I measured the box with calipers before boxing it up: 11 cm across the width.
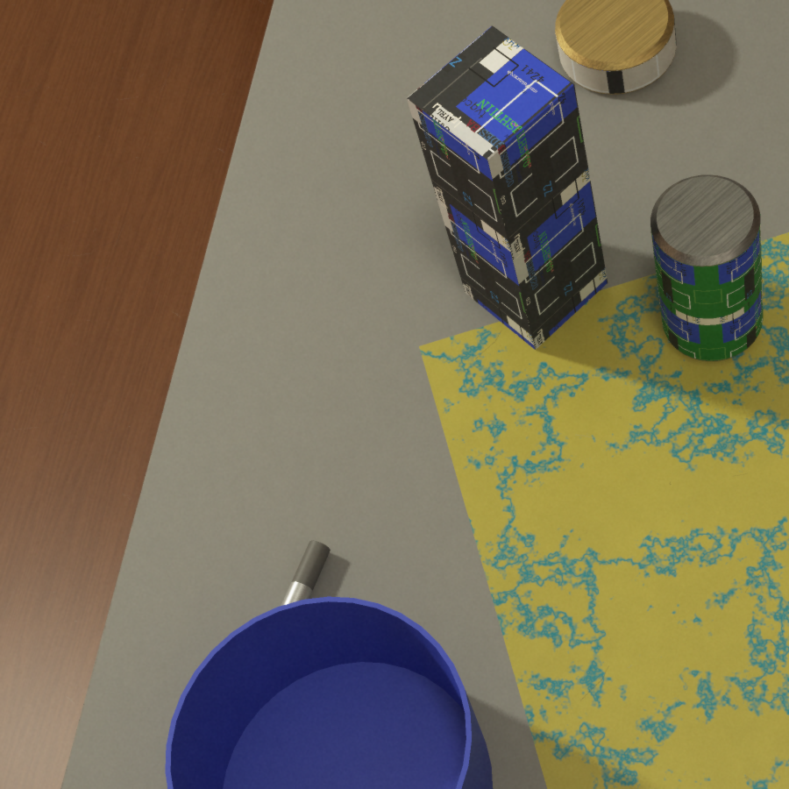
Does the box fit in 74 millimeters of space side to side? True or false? False
